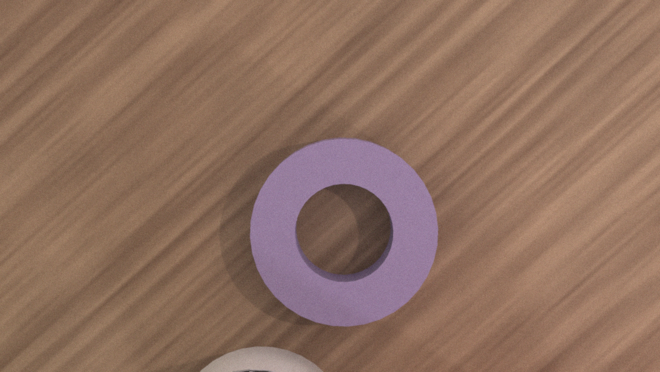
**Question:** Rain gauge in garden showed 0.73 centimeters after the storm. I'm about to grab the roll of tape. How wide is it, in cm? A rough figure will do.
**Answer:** about 6 centimeters

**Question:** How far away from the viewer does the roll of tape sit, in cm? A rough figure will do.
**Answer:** about 44 centimeters

